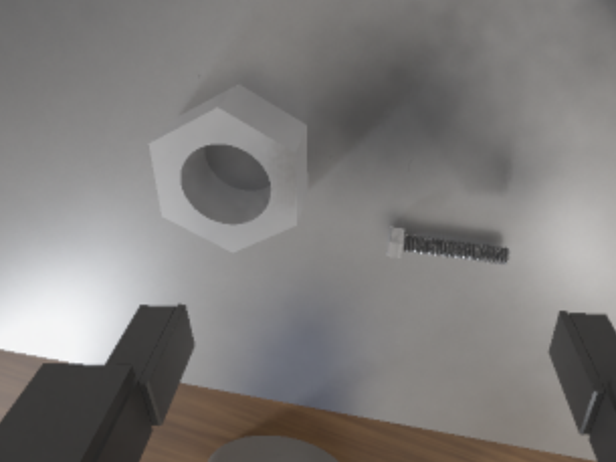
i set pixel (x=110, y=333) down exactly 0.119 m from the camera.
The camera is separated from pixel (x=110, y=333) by 0.119 m.
